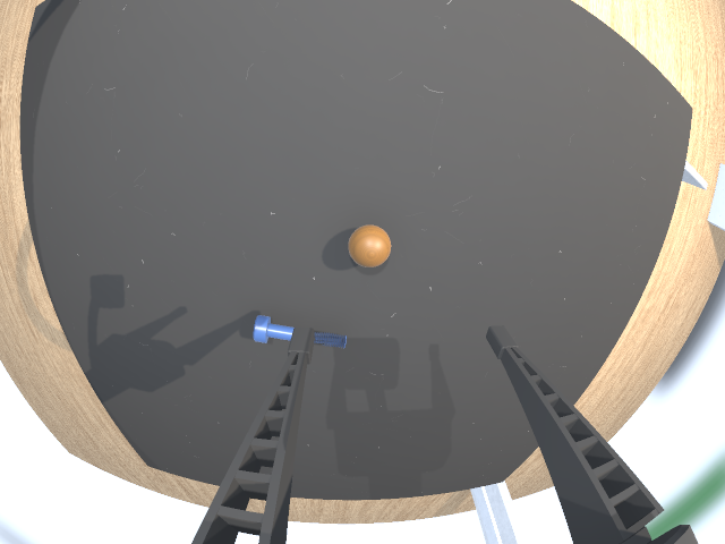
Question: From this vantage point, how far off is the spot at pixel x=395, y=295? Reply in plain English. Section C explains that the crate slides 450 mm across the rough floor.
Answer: About 322 mm.

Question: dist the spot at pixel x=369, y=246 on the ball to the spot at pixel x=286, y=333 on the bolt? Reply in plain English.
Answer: About 140 mm.

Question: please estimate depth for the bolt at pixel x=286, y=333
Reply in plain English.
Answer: About 310 mm from the camera.

